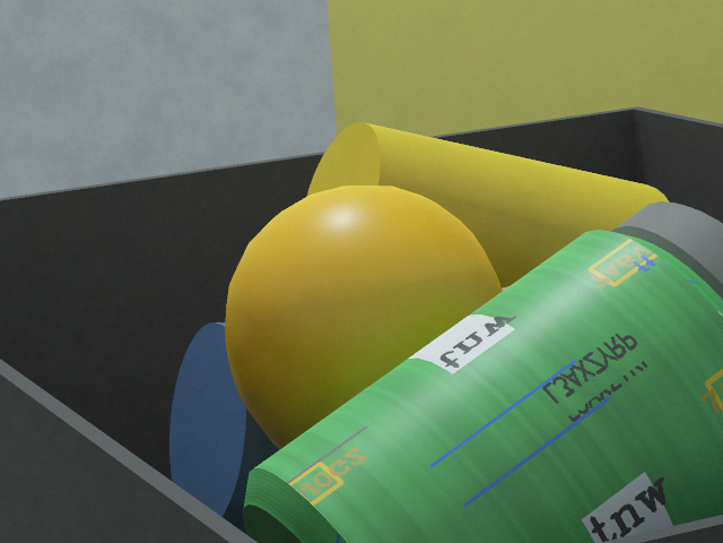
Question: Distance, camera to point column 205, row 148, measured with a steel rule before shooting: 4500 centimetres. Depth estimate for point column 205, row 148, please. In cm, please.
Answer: About 321.3 centimetres, going by the photo. Is 4500 centimetres a typo?

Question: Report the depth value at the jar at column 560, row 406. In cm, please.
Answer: ~52.5 centimetres

